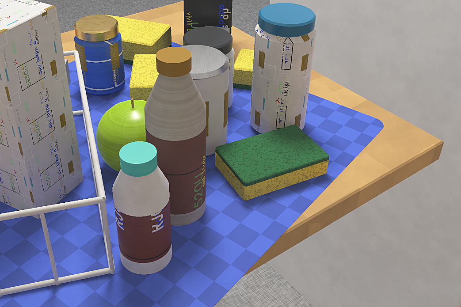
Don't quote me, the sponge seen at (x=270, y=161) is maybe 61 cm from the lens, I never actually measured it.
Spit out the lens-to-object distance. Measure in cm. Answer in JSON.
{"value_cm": 58.6}
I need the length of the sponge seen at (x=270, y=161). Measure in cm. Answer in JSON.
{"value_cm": 11}
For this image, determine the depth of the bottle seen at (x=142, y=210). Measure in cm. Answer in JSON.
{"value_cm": 44.9}
